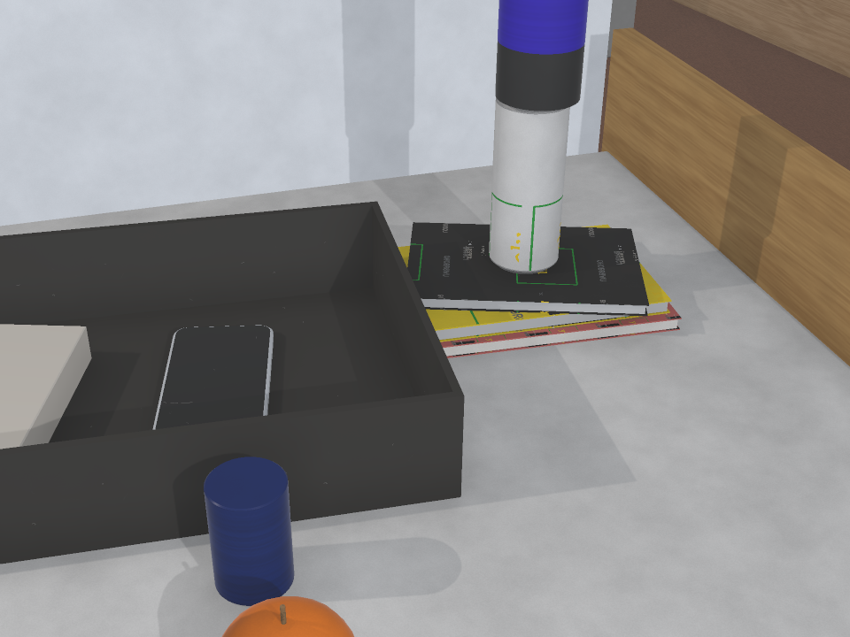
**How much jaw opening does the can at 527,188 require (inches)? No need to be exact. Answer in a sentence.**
Width-wise, the can at 527,188 comes in at 2 in.

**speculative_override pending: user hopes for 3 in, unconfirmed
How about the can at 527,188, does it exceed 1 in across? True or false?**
true

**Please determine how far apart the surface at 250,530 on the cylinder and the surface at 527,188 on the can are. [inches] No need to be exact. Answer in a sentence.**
The vector from the surface at 250,530 on the cylinder to the surface at 527,188 on the can has a length of 14 in.

